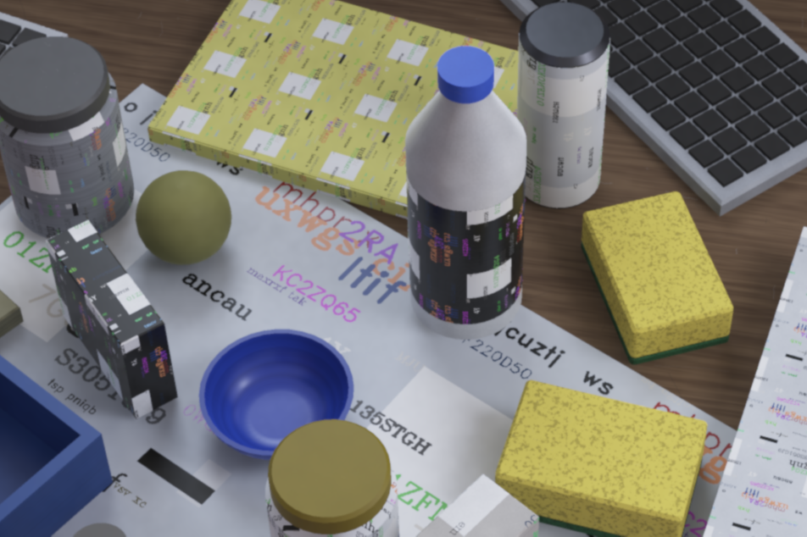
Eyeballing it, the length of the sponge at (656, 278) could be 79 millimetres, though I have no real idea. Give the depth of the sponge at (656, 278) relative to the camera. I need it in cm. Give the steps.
Actual size ≈ 10.0 cm
Opposite edges: (625, 202), (688, 350)
Size in pixels = √((688 - 625)² + (350 - 202)²) = 161 px
Focal length ≈ 2120 px
Distance from the camera = focal length · actual size / size in pixels = 2120 · 10.0 / 161 = 131.7 cm
